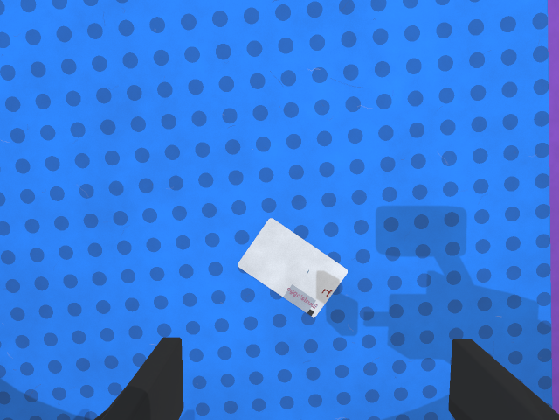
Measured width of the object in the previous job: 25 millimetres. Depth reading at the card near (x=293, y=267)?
294 millimetres
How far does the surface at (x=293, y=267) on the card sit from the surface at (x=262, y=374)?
107 millimetres
